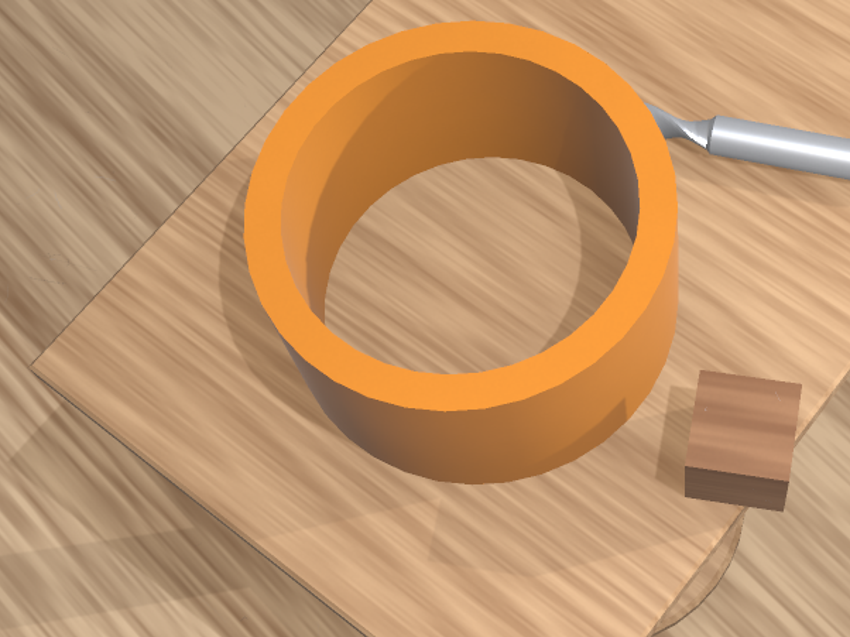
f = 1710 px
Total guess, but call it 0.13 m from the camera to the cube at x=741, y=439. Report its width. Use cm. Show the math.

Distance ≈ 36.2 cm
Edges: (691, 432), (793, 448)
Span in pixels = √((793 − 691)² + (448 − 432)²) = 103 px
True span = distance × span in pixels / focal length = 36.2 × 103 / 1710 = 2.2 cm
